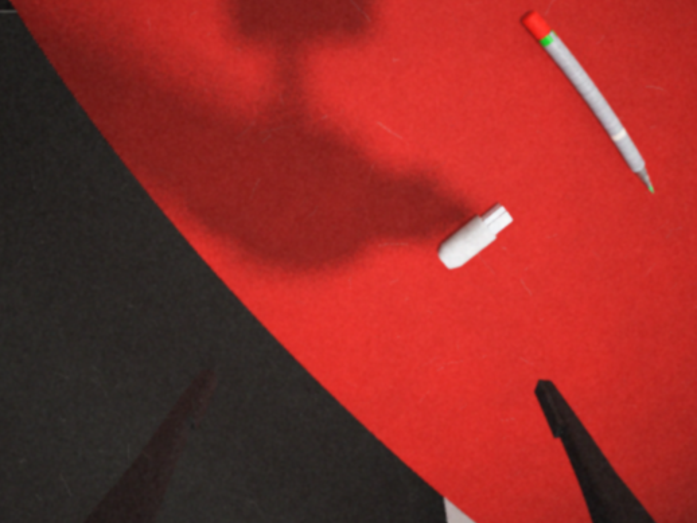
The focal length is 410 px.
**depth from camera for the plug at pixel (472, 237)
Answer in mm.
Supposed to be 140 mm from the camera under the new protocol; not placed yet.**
243 mm

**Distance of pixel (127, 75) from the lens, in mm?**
212 mm

